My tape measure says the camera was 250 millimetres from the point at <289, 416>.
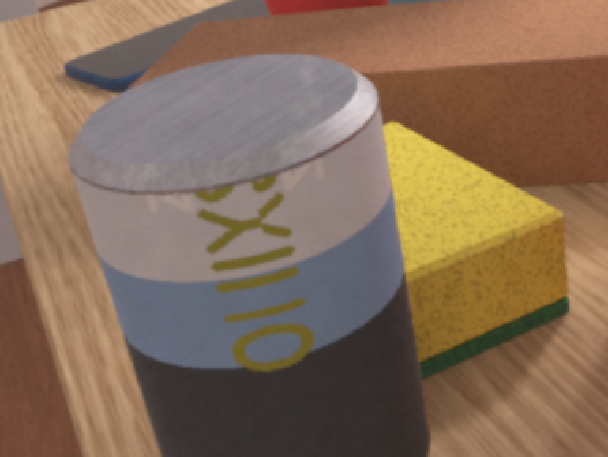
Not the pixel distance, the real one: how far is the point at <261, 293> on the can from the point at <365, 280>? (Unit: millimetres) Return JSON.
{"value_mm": 27}
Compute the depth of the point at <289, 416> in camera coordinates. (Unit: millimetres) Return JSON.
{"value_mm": 250}
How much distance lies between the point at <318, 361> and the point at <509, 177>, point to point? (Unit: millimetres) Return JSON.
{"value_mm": 211}
